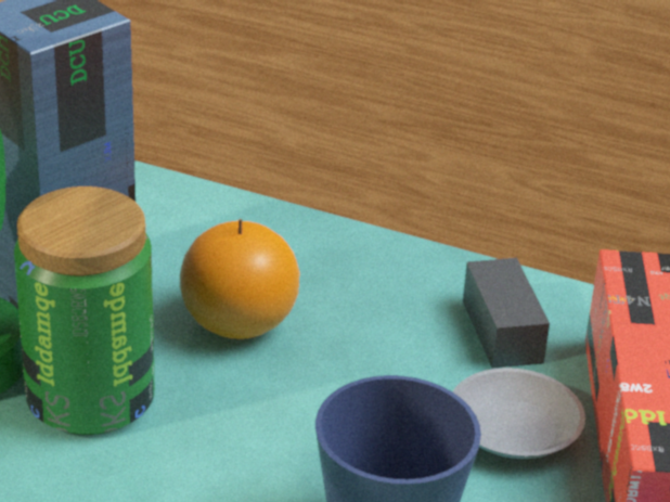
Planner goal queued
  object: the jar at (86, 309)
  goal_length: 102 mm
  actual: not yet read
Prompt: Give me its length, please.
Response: 142 mm

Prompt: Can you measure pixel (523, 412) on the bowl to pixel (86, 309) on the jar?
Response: 269 mm

